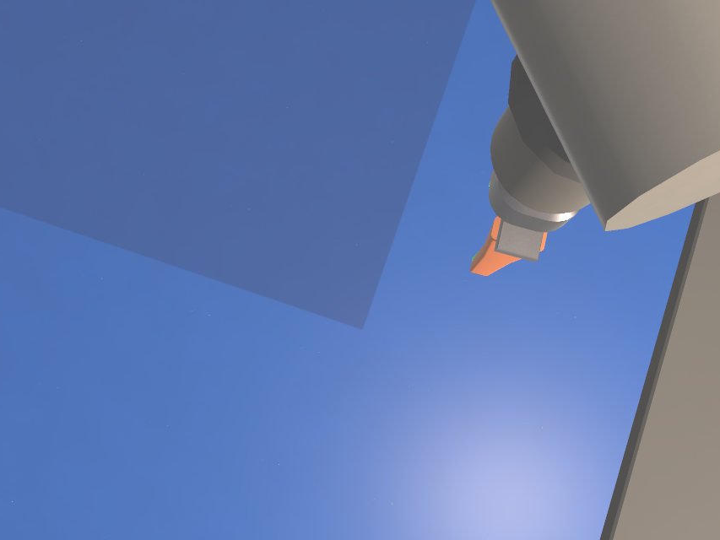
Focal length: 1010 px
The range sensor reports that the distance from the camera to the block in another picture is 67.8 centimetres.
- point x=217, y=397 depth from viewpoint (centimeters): 132.1
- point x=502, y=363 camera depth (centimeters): 132.7
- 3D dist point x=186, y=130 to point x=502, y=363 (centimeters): 53.2
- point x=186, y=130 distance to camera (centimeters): 139.5
